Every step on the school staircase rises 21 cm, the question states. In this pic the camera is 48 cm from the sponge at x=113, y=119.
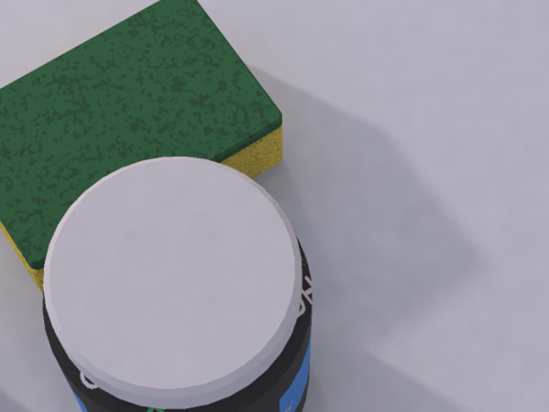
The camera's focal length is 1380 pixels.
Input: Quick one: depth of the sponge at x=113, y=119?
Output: The camera sees the sponge at x=113, y=119 at a depth of 48 cm.
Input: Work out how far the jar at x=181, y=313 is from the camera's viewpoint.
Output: The z-distance from the camera to the jar at x=181, y=313 is 37.9 cm.
